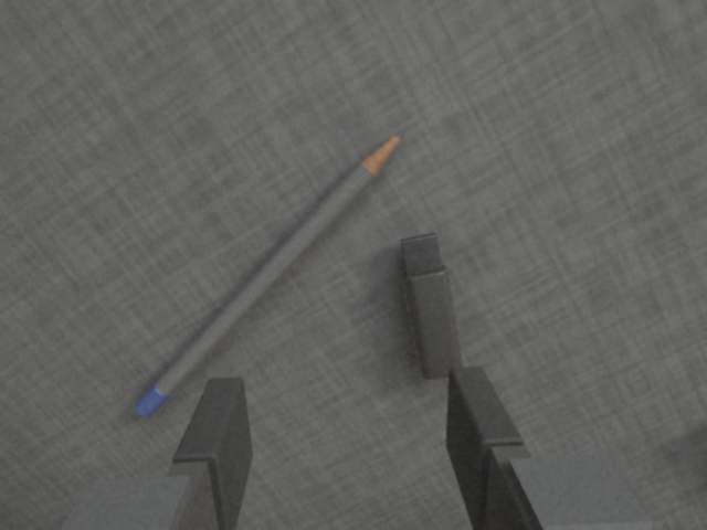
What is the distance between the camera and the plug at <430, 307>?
around 15.6 cm

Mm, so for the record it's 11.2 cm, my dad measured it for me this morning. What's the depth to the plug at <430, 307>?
11.2 cm

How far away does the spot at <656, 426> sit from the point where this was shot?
around 12.9 cm

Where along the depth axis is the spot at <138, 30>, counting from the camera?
around 10.2 cm

